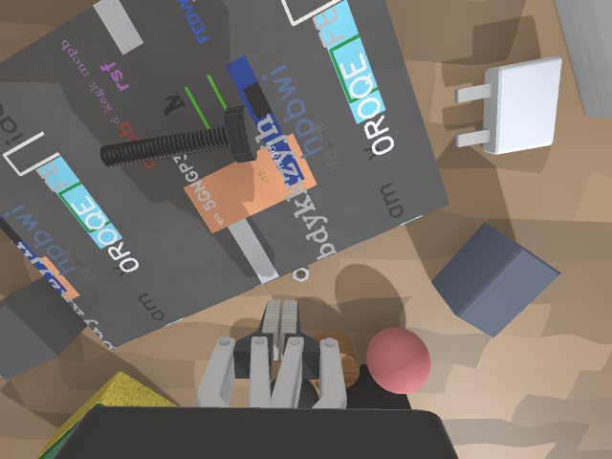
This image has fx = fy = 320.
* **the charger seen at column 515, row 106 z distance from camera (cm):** 15.6
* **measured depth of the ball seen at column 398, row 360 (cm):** 18.7
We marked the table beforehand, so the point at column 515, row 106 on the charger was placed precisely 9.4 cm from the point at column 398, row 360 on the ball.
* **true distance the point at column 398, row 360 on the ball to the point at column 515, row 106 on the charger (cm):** 9.4
